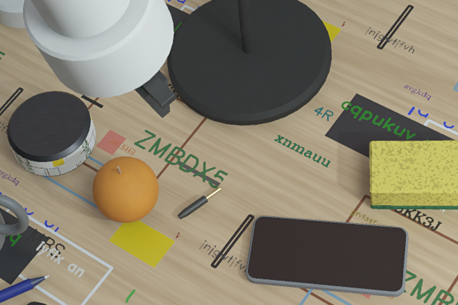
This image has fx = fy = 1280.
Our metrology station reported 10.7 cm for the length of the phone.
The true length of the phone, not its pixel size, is 10.7 cm.
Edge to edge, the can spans 6.4 cm.
